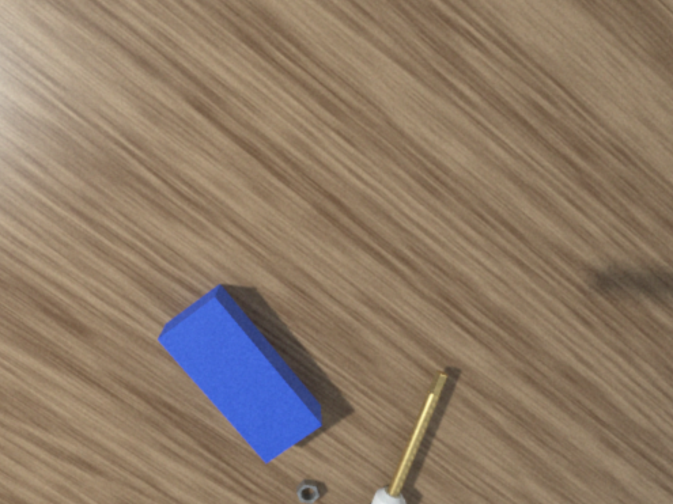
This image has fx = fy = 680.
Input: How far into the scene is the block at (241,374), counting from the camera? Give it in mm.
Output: 287 mm
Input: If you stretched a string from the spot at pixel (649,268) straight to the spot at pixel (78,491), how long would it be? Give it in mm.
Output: 283 mm
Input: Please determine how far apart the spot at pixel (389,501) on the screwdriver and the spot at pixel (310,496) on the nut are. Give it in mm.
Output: 38 mm
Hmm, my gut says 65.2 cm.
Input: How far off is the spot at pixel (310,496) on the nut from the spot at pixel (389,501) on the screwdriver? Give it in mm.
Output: 38 mm
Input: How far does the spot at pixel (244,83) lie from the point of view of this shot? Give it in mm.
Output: 276 mm
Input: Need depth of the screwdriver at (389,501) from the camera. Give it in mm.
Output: 313 mm
